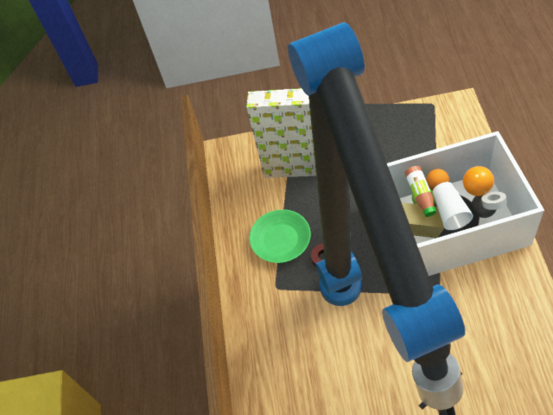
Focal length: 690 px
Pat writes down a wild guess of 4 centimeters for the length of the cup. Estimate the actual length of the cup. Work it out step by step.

Distance from the camera: about 175.7 cm
Endpoints: (436, 187), (462, 226)
Apparent span = sqrt((462 - 436)^2 + (226 - 187)^2) = 47 px
True span = distance from the camera * apparent span / focal length = 175.7 * 47 / 690 = 12.0 cm
